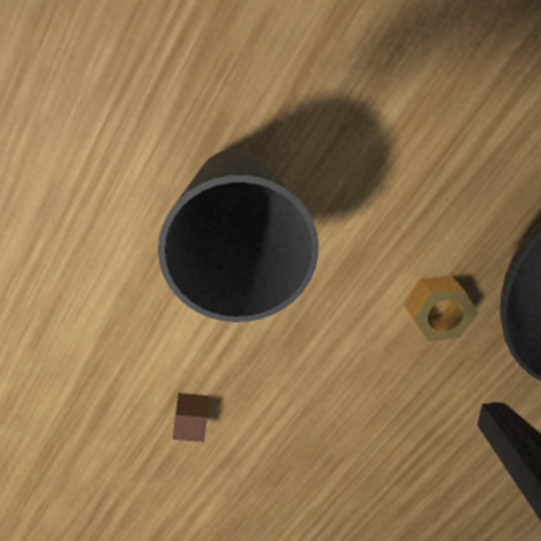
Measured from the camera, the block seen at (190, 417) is 35.7 centimeters away.
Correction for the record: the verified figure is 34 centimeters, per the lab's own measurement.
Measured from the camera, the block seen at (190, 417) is 34 centimeters away.
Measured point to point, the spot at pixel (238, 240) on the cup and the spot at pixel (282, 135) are 6.8 centimeters apart.
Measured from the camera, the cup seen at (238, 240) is 27.8 centimeters away.
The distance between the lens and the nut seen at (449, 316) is 33.8 centimeters.
